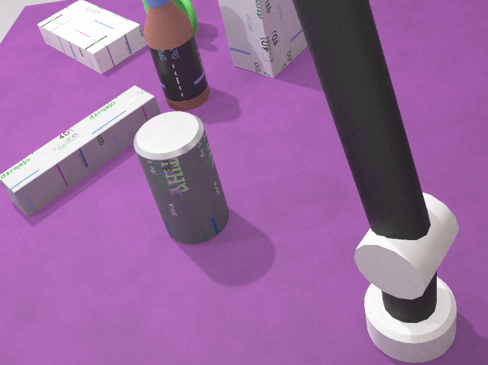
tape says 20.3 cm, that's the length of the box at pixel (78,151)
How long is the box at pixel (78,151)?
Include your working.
Real size = 20.3 cm, as given
Answer: 20.3 cm
